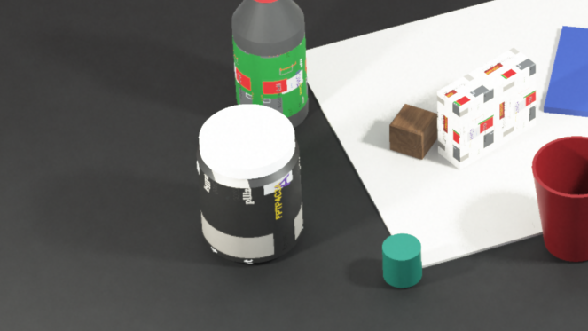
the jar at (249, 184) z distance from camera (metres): 3
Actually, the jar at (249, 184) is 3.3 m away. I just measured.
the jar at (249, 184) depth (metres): 3.3
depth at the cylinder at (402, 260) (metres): 3.3
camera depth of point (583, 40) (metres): 3.6
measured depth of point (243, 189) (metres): 3.3
